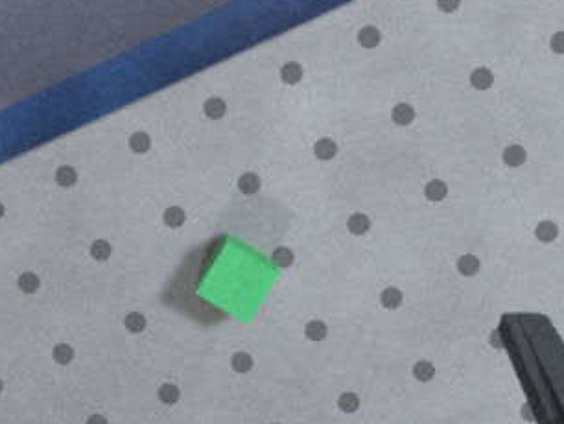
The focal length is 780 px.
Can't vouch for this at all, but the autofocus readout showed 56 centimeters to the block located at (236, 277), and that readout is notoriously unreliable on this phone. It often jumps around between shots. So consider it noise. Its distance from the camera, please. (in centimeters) Approximately 44 centimeters.
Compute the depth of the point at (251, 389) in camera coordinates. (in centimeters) 48.7 centimeters or so.
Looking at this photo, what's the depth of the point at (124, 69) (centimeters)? The camera is 133.8 centimeters from the point at (124, 69).
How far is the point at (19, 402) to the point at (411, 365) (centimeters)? roughly 24.4 centimeters
